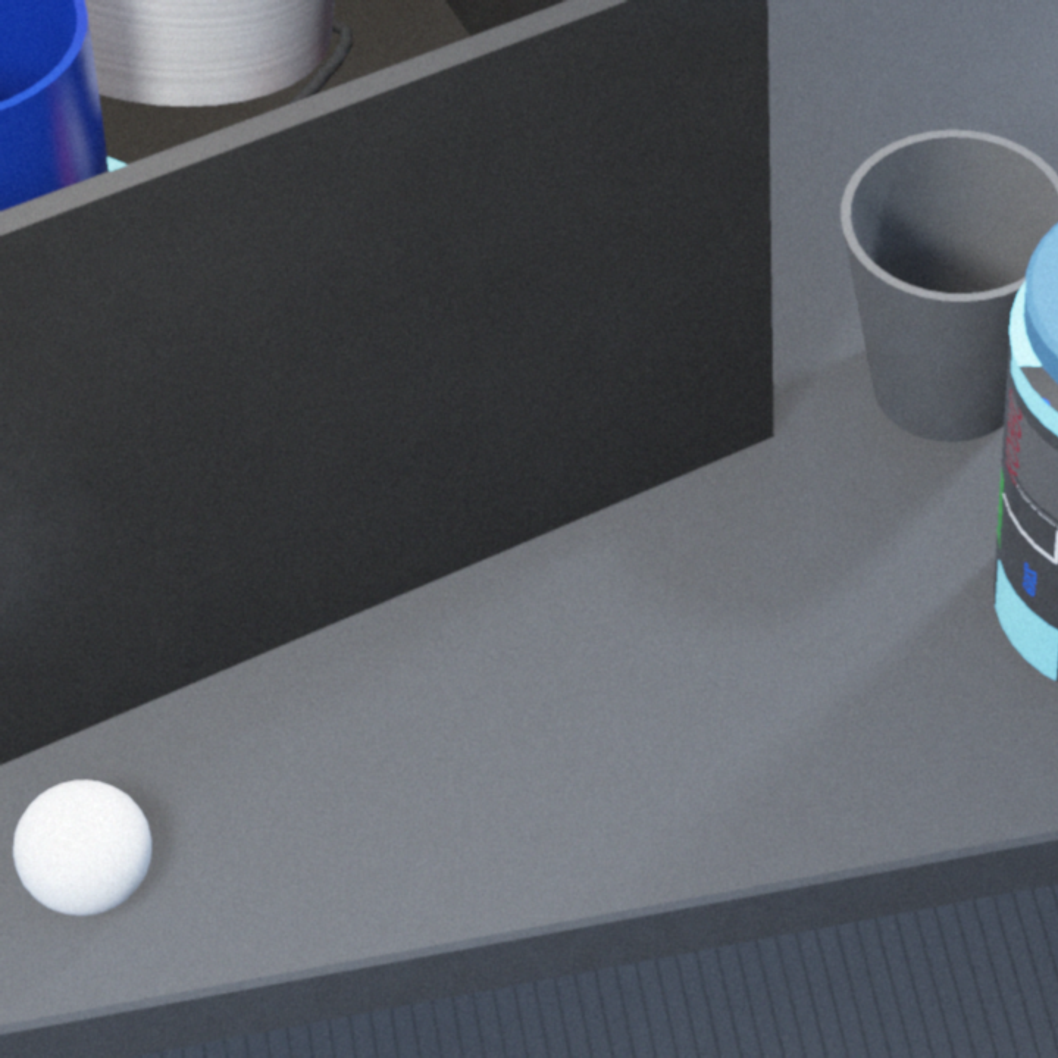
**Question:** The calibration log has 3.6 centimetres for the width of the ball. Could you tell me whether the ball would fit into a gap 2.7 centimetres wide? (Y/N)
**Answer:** N

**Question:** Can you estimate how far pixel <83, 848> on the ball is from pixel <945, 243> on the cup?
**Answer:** It comes to 32.4 centimetres.

